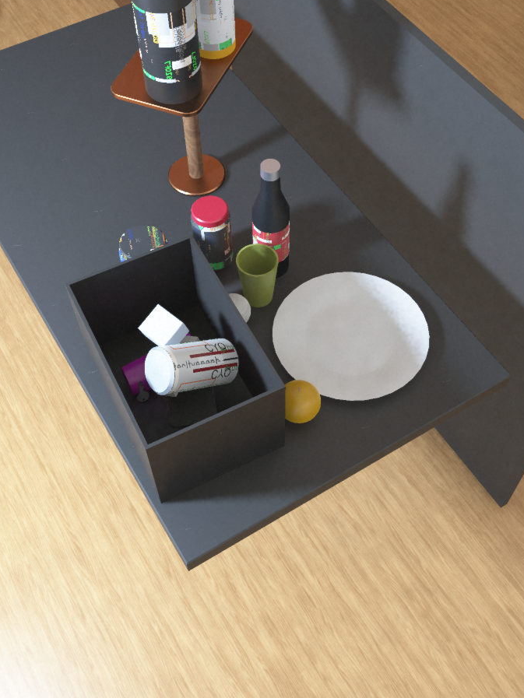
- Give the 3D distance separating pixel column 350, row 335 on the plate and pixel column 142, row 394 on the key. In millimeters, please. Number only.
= 350
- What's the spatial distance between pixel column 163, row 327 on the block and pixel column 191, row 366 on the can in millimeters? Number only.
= 90
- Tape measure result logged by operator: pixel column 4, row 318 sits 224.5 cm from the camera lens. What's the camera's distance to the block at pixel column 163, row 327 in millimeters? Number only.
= 1175
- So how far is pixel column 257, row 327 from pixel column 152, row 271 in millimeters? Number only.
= 199
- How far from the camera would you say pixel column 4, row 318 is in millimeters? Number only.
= 2245
